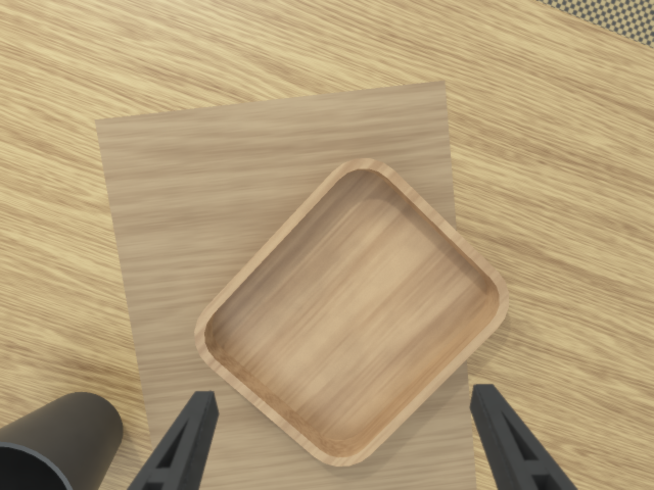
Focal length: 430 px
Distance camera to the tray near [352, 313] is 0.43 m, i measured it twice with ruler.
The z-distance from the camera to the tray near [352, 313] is 0.43 m.
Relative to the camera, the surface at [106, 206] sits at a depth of 0.416 m.
